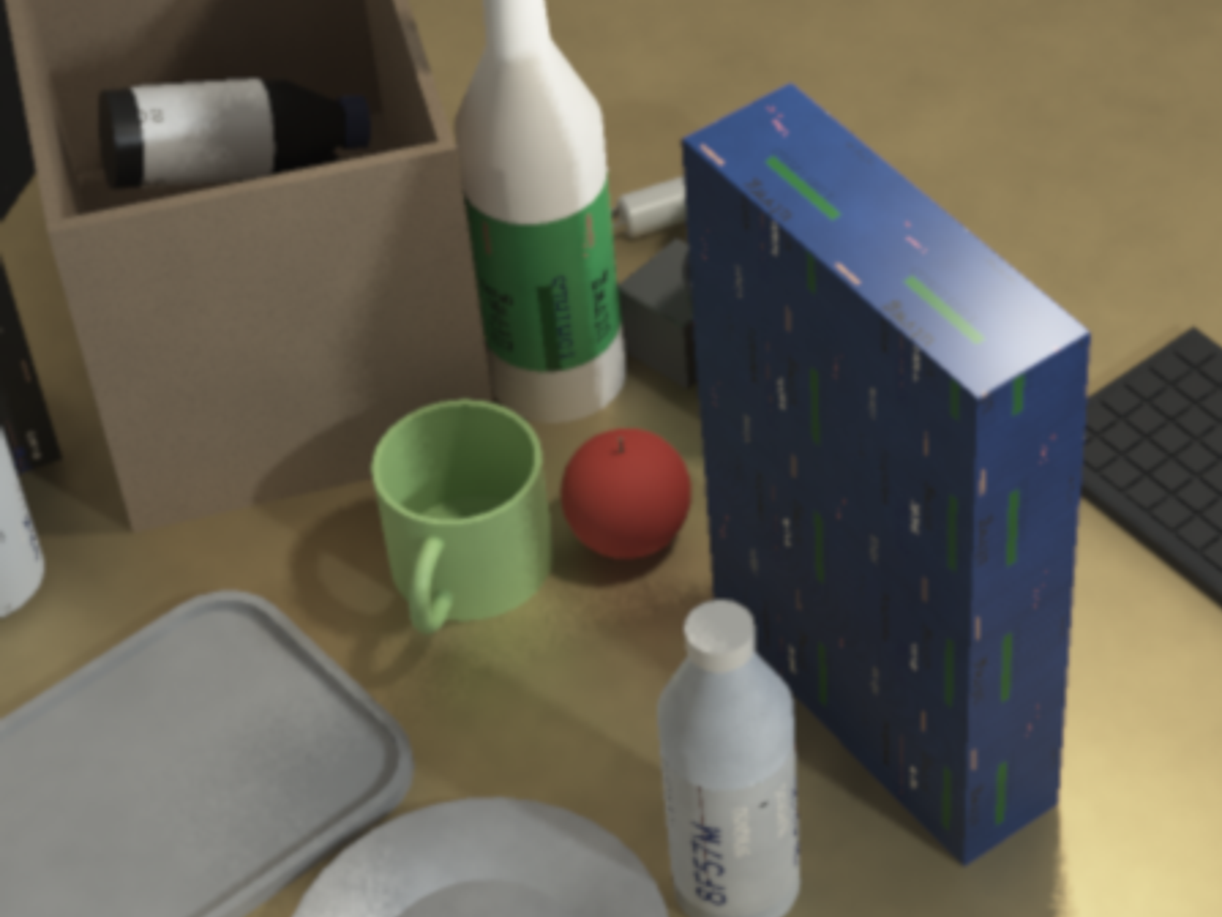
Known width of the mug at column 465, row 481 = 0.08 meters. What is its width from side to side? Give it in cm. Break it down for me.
Physical size = 8.0 cm (your figure)
Answer: 8.0 cm
